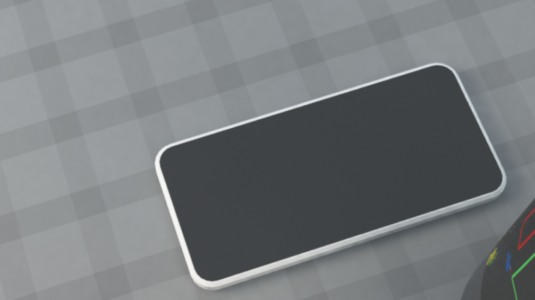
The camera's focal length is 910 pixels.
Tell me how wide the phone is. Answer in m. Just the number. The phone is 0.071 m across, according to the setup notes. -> 0.071
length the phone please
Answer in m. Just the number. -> 0.146
